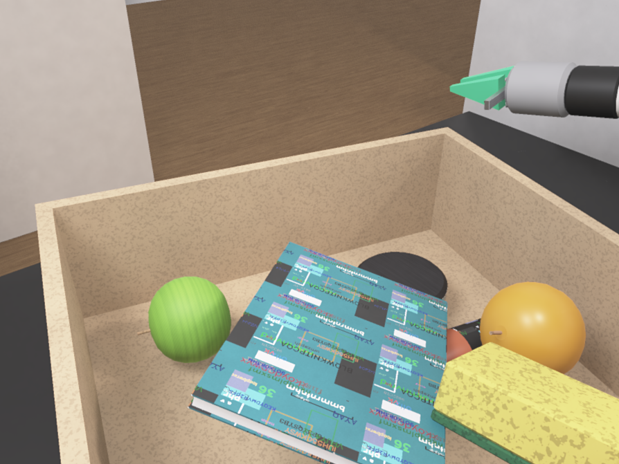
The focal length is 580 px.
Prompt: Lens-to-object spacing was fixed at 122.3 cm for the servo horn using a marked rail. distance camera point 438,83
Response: The camera is 298.5 cm from point 438,83.

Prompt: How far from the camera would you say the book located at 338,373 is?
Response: It's about 35.3 cm away.

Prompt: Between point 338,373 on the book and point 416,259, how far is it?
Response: Close to 22 cm.

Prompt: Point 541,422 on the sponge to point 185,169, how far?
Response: The distance is about 197.9 cm.

